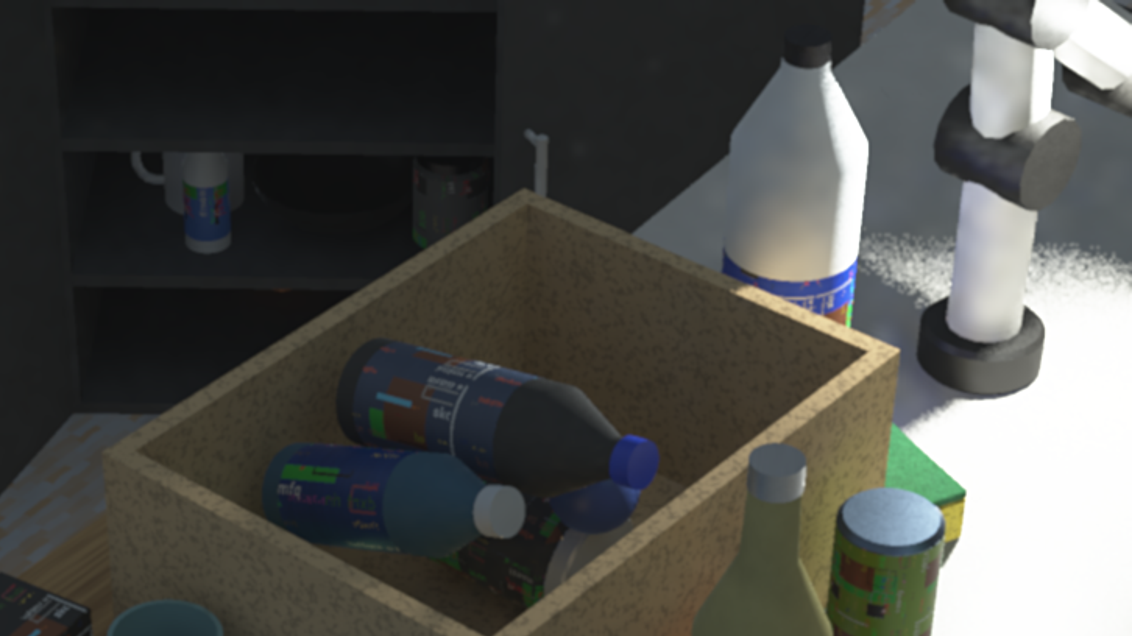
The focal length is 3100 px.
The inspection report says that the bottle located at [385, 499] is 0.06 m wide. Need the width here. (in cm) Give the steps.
Physical size = 6.0 cm (given)
There's nothing to calculate: the width is 6.0 cm.
